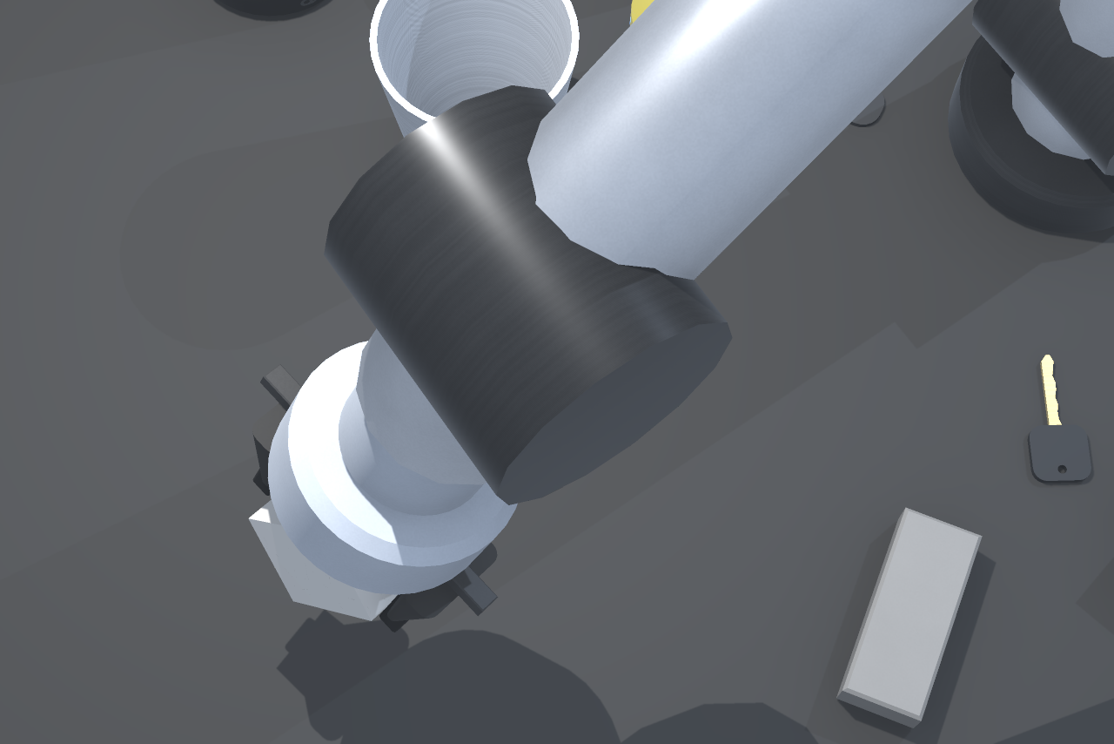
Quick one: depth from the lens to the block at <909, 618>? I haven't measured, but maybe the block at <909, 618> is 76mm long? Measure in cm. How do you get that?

Physical span ≈ 8.7 cm
Opposite edges: (877, 713), (943, 522)
Apparent span = √((943 − 877)² + (713 − 522)²) = 202 px
Focal length ≈ 1900 px
Depth = focal length × physical span ÷ apparent span = 1900 × 8.7 ÷ 202 = 81.8 cm
